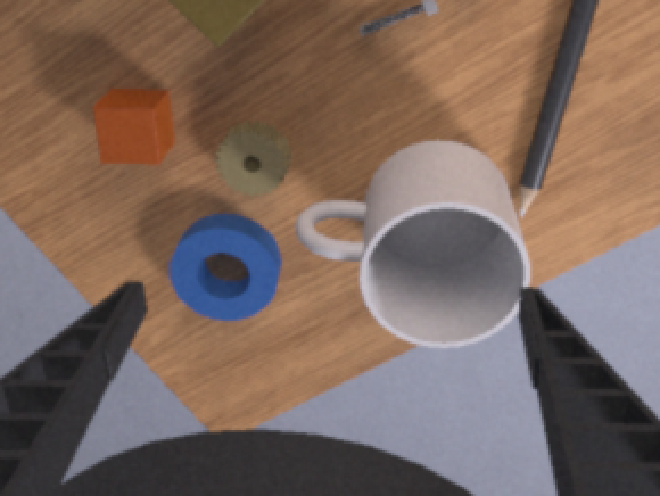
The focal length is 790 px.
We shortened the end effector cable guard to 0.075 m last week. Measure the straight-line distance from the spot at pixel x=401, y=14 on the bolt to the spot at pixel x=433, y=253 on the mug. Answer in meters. Looks like 0.148 m.
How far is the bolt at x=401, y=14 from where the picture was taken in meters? Roughly 0.401 m.
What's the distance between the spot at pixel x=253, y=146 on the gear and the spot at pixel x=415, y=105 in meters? It's about 0.093 m.
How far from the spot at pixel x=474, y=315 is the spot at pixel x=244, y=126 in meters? About 0.164 m.
